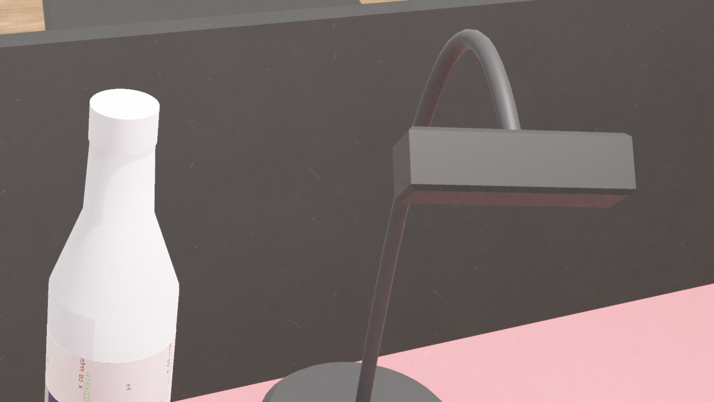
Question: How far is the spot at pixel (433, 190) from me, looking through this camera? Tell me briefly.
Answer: Around 21.6 in.

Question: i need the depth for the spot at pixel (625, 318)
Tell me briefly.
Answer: 38.4 in.

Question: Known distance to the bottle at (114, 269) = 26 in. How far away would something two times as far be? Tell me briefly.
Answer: That would be 52 in.

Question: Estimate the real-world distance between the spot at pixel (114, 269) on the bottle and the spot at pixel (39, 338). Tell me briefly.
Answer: It comes to 17.1 in.

